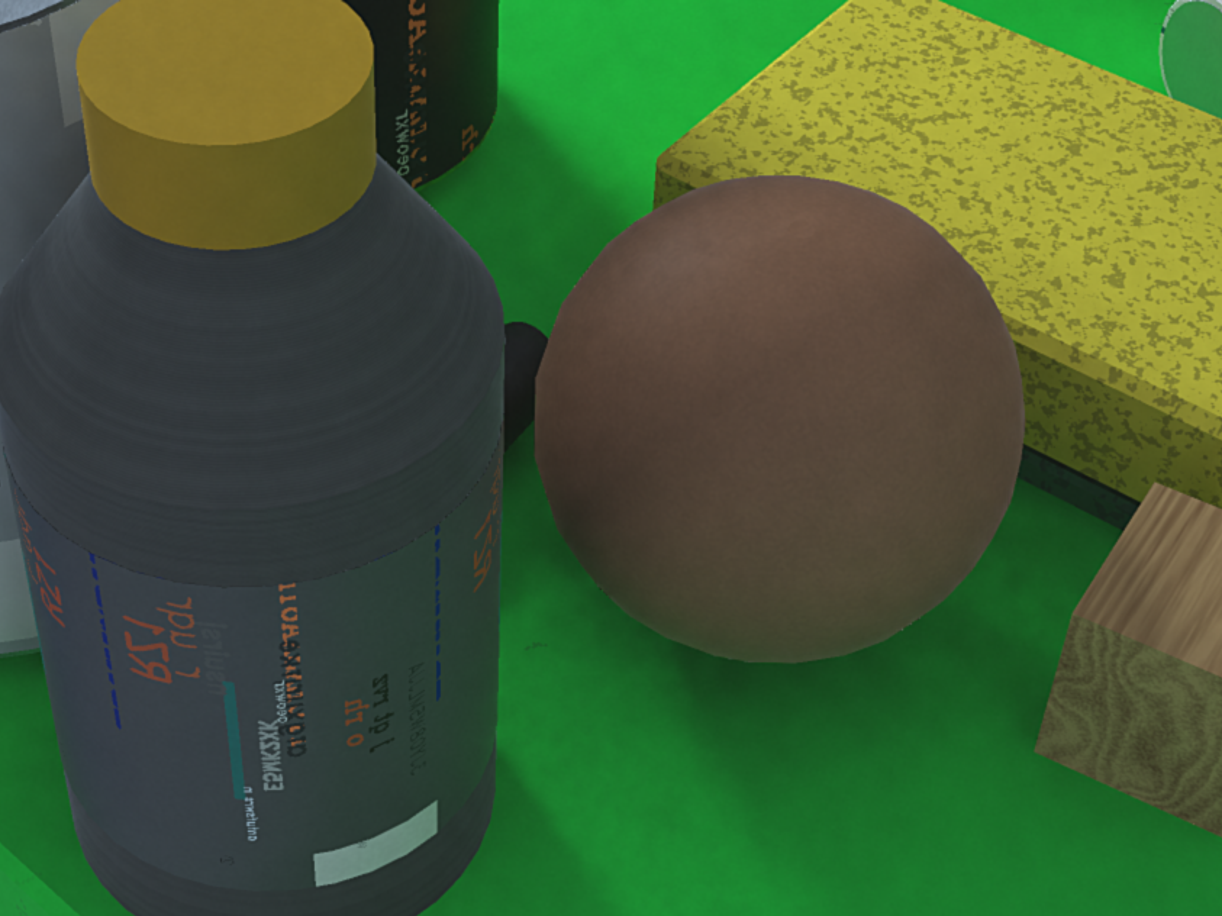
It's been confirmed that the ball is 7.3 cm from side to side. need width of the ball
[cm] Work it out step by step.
Physical size = 7.3 cm (your figure)
So the width is 7.3 cm.
